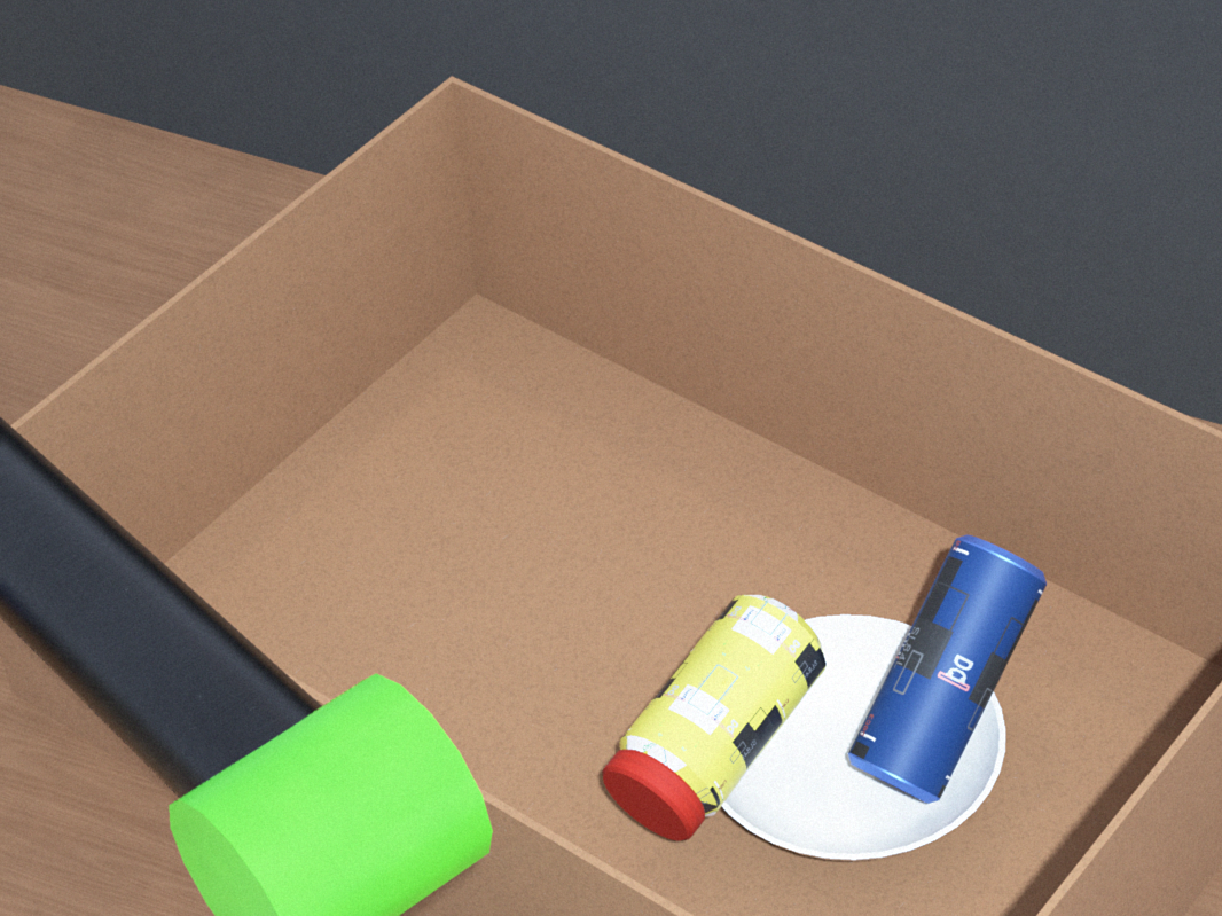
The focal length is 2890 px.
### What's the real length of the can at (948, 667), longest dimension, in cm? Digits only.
13

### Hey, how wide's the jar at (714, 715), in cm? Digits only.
6

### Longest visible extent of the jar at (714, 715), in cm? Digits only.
13

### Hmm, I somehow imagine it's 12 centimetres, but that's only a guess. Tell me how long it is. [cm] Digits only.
13

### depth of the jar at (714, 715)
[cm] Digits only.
144

